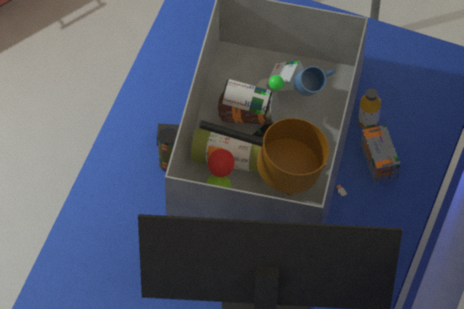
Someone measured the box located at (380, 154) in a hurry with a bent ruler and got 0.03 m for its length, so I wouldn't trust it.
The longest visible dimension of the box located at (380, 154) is 0.14 m.
